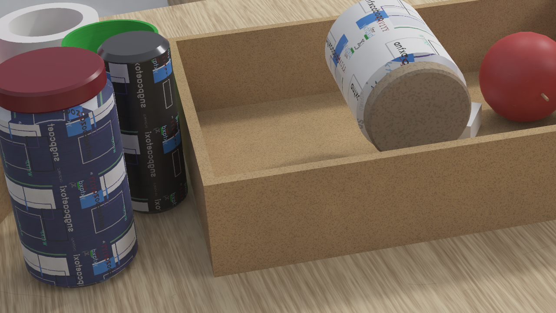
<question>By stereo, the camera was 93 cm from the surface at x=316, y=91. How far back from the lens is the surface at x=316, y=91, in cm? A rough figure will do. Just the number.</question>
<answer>93</answer>
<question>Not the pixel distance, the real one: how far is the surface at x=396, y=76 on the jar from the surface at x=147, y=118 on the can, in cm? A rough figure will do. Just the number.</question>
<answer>18</answer>
